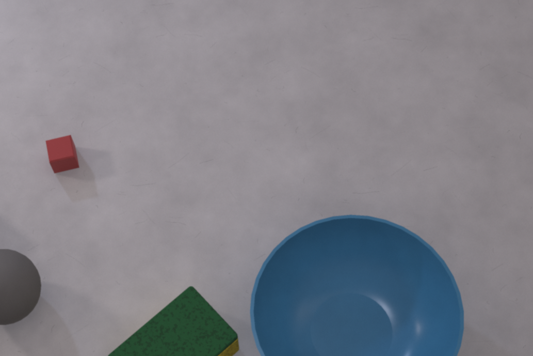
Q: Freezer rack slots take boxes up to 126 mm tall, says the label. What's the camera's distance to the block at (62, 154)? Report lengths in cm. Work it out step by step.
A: Physical span ~ 2.6 cm
Endpoints: (48, 157), (75, 151)
Span in pixels = sqrt((75 - 48)**2 + (157 - 151)**2) = 28 px
Focal length ~ 950 px
Depth = focal length * physical span / span in pixels = 950 * 2.6 / 28 = 88.2 cm
